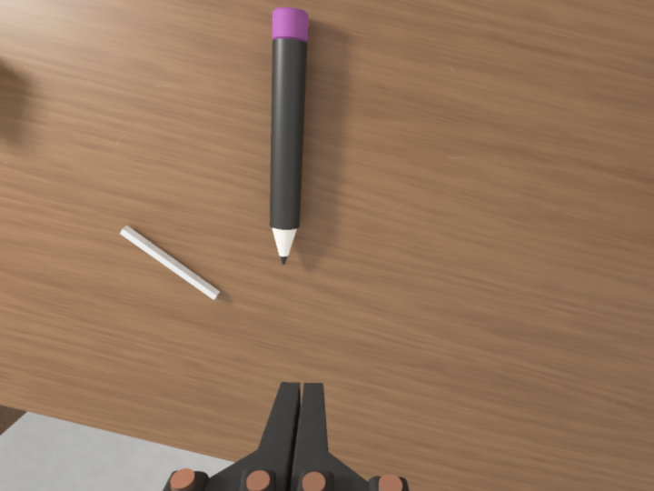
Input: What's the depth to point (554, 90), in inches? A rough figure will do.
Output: 8 inches.
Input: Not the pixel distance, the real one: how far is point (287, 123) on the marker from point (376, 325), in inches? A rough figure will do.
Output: 6 inches.
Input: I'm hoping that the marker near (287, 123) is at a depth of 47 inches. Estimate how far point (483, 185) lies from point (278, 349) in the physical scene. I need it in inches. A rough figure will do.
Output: 7 inches.
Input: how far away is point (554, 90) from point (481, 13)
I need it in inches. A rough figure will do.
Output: 2 inches.
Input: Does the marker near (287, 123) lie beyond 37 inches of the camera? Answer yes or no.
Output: No.
